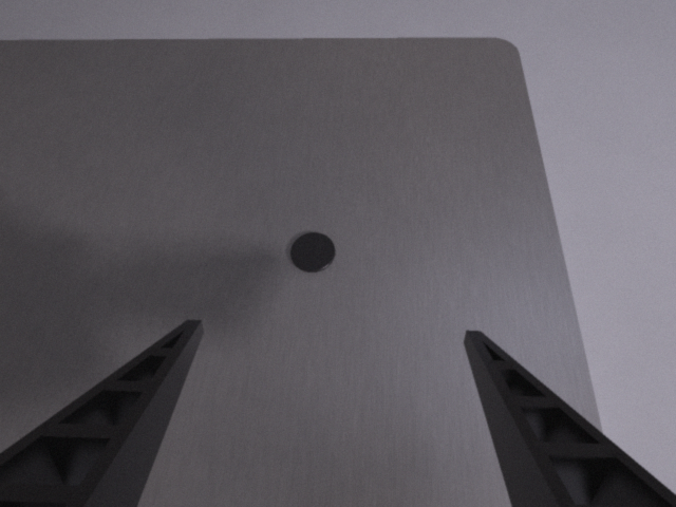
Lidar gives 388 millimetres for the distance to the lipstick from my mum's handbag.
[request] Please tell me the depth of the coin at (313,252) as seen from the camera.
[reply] 215 millimetres
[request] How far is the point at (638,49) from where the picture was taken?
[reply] 286 millimetres
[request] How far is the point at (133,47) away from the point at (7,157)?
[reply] 122 millimetres
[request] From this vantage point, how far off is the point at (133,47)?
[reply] 315 millimetres
